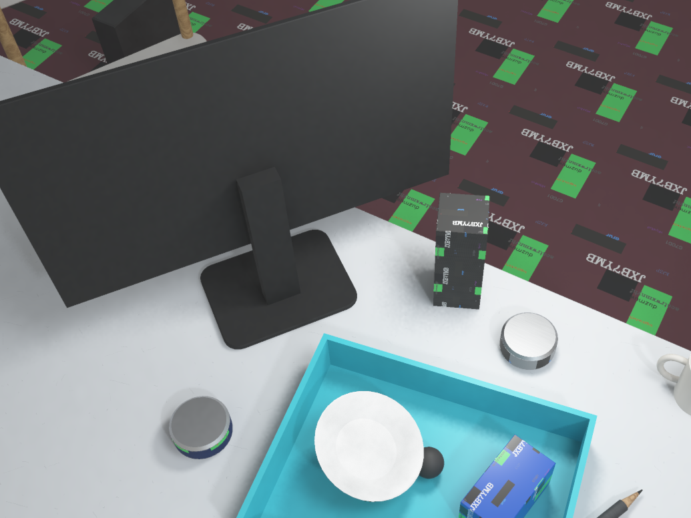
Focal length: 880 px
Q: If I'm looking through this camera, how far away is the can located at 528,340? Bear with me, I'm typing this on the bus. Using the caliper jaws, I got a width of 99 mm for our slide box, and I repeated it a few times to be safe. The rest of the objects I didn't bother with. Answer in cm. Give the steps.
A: Real size ≈ 8.2 cm
Opposite edges: (501, 335), (556, 346)
Size in the image = √((556 - 501)² + (346 - 335)²) = 56 px
Distance from the camera = focal length · real size / size in the image = 880 · 8.2 / 56 = 128.9 cm
